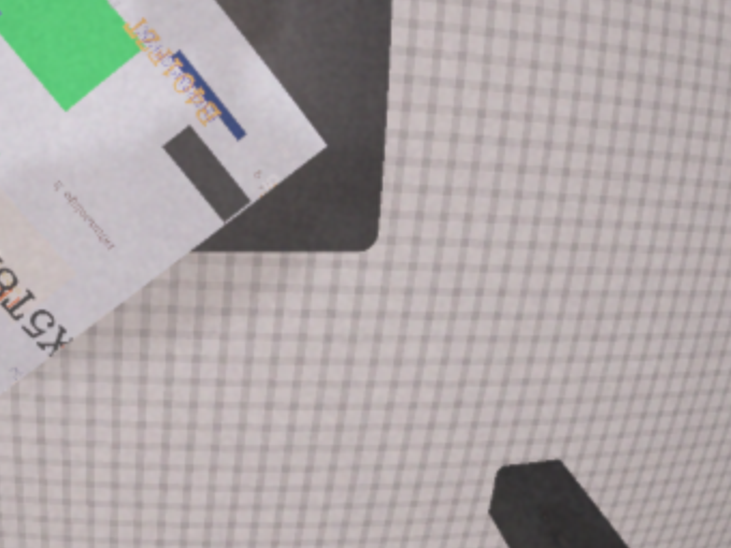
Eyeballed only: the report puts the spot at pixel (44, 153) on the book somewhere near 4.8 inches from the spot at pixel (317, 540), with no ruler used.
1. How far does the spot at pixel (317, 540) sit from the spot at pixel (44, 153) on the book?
Approx. 11.6 inches
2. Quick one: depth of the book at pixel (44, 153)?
Approx. 12.9 inches
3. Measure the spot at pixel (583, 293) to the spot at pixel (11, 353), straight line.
Approx. 12.7 inches
